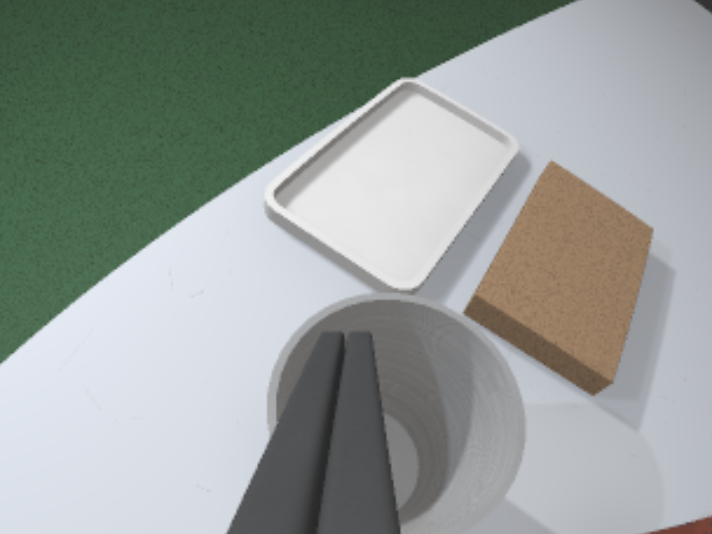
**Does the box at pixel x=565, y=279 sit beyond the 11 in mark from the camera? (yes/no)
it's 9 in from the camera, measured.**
no

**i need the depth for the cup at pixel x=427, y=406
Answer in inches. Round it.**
approximately 7 in

